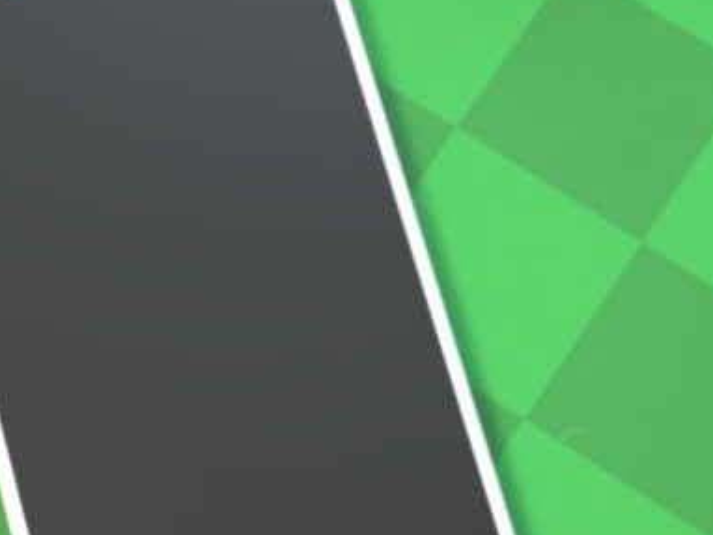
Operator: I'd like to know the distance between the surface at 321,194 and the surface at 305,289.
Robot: Approx. 16 mm
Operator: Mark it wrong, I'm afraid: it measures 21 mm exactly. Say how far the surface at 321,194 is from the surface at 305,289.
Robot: 21 mm
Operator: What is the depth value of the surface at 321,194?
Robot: Approx. 537 mm
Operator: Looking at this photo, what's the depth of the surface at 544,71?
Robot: Approx. 559 mm
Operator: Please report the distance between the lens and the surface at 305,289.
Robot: Approx. 531 mm
